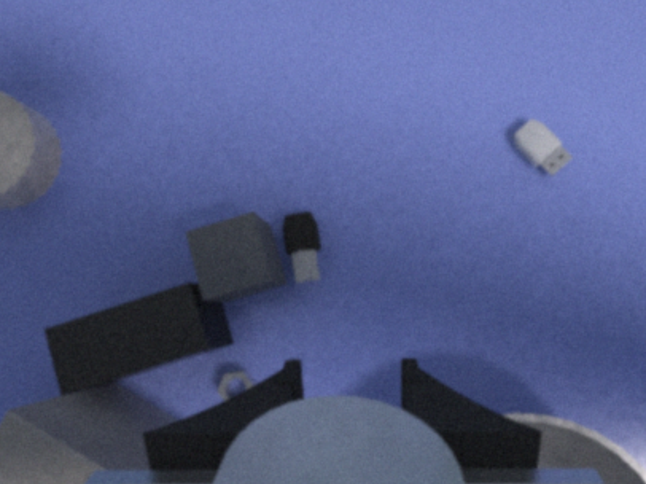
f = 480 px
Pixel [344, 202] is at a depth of 253mm.
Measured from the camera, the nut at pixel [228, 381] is 239mm away.
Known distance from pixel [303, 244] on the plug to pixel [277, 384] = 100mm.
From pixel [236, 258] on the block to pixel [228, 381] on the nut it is 63mm.
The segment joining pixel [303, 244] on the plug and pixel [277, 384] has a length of 100mm.
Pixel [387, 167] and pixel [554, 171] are 82mm apart.
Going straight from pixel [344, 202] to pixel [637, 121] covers 154mm.
